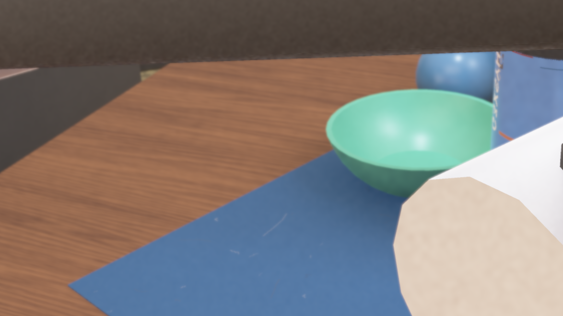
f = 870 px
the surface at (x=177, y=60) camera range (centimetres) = 24
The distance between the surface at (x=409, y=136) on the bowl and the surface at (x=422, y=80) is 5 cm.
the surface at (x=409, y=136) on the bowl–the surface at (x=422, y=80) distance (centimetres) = 5
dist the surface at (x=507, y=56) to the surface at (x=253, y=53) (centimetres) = 21
